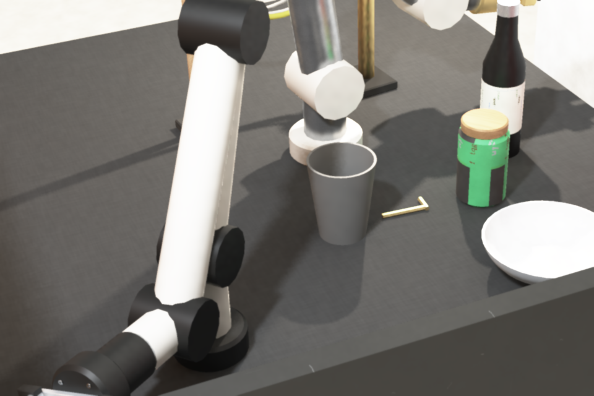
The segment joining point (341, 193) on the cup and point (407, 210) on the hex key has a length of 14.3 cm.
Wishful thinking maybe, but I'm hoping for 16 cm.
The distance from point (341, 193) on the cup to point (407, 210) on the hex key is 14.3 cm.
